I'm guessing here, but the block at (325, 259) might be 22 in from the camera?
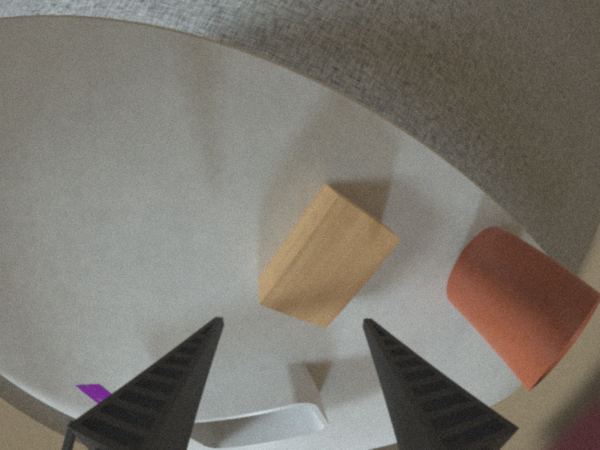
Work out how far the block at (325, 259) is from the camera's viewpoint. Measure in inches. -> ~4.9 in
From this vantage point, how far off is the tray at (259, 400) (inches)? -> ~6.3 in
